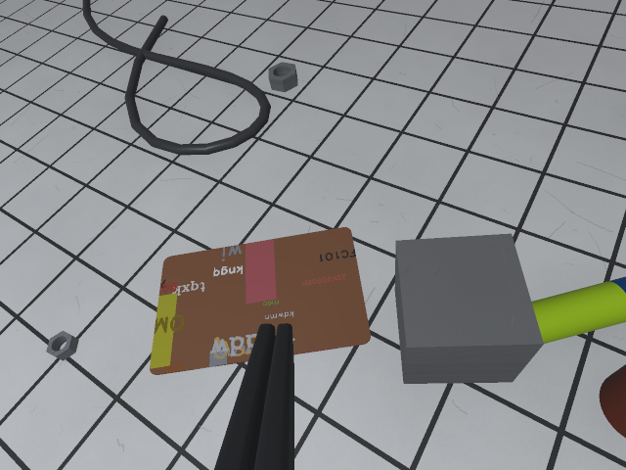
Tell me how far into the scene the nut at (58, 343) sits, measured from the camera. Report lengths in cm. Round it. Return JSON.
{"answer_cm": 17}

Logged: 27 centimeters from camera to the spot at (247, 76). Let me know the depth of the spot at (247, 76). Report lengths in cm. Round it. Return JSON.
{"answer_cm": 27}

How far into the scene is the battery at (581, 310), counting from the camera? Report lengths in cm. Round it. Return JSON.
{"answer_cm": 14}

